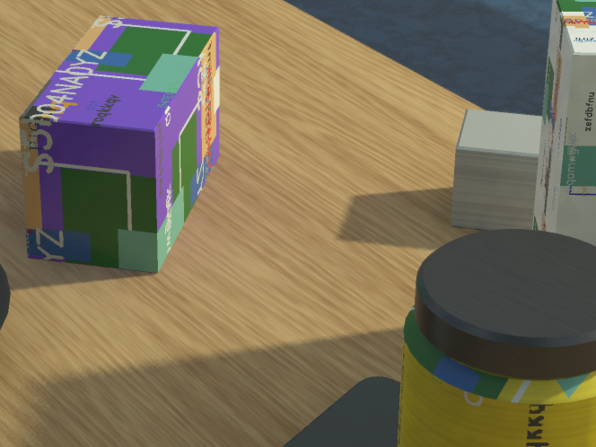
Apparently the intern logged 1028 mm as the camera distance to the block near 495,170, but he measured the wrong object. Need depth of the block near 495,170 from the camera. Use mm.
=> 873
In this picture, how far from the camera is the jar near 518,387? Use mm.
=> 530
